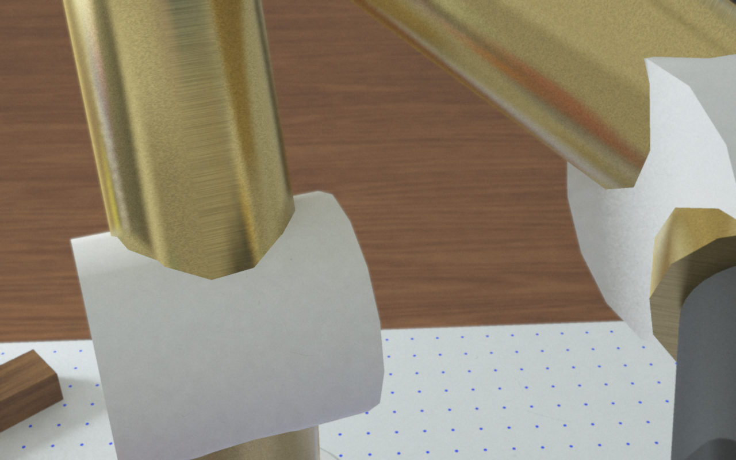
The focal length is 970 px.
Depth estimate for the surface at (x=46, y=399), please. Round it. approx. 0.62m
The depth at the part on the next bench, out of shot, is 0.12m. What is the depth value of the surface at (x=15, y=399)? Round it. approx. 0.61m
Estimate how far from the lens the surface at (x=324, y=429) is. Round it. approx. 0.61m
